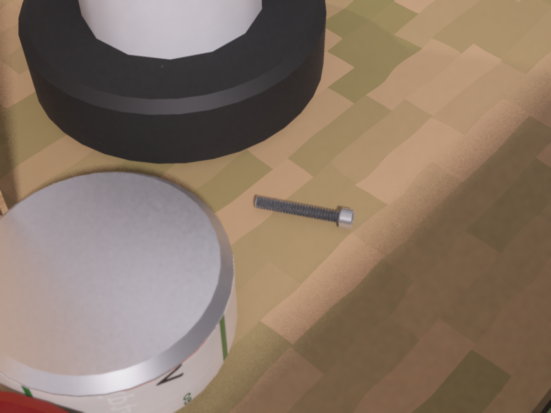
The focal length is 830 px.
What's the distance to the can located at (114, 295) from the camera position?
Around 25.1 cm.
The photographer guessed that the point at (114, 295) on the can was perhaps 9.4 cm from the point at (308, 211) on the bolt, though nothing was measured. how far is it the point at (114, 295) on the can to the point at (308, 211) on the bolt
Around 8.9 cm.
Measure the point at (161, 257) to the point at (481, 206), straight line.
Around 13 cm.
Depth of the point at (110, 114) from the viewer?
Around 31.1 cm.
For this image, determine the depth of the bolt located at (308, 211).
Around 31 cm.
